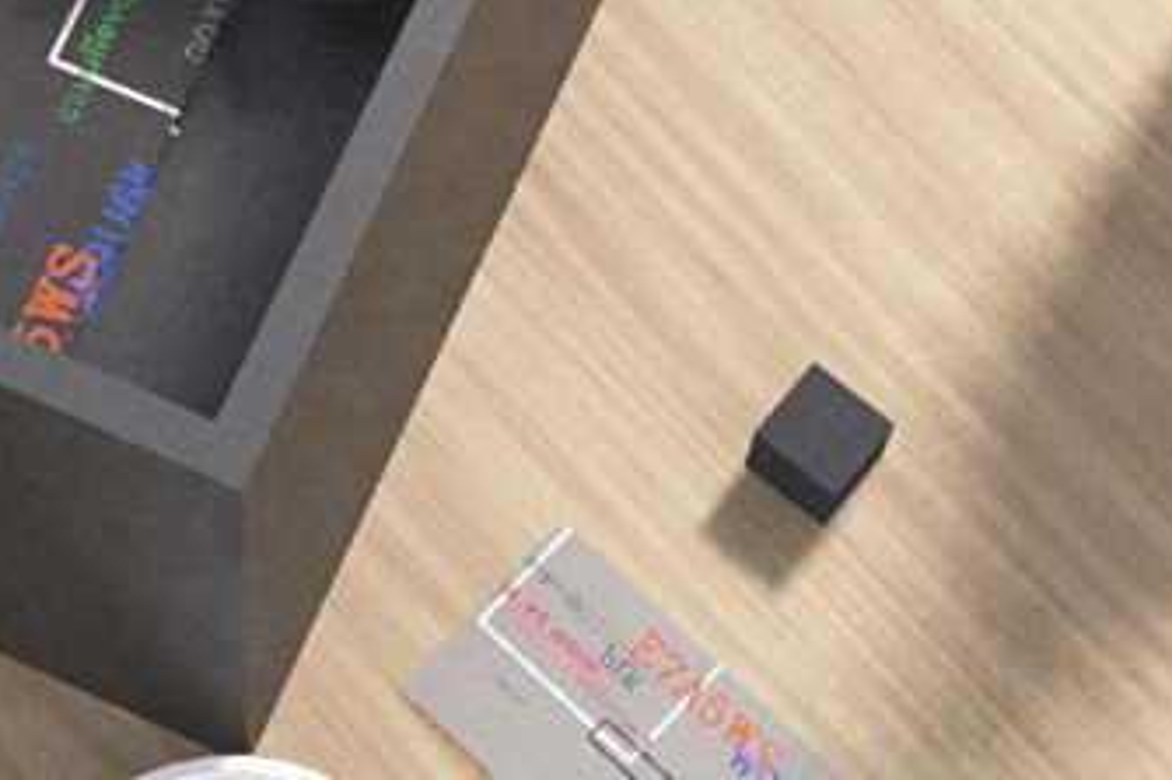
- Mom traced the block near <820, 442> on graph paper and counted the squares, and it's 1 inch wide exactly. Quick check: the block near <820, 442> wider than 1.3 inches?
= No
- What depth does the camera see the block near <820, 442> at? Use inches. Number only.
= 43.3
